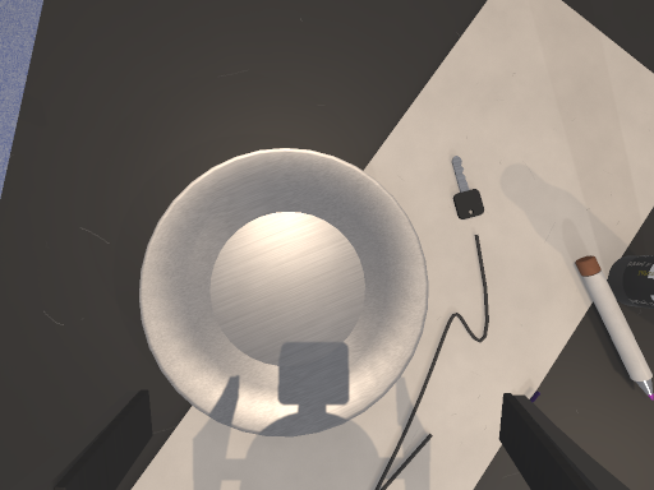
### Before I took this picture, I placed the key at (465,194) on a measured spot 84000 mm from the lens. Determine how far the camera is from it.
84000 mm can't be right. It looks like about 322 mm.

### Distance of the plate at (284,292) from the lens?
Around 304 mm

